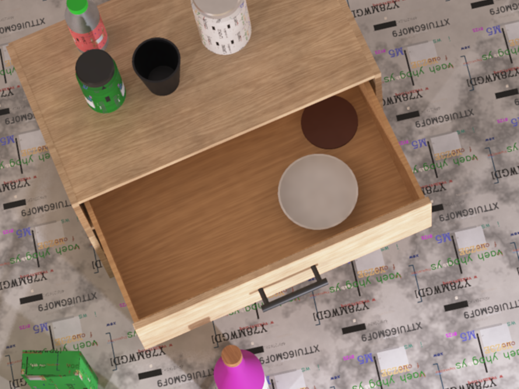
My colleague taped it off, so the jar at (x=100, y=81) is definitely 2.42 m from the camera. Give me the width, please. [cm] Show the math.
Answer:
Distance = 242.0 cm (as stated)
Edge pixels: (81, 88), (119, 73)
Size in the image = sqrt((119 - 81)^2 + (88 - 73)^2) = 41 px
Focal length: about 2040 px
Real size = distance * size in the image / focal length = 242.0 * 41 / 2040 = 4.9 cm
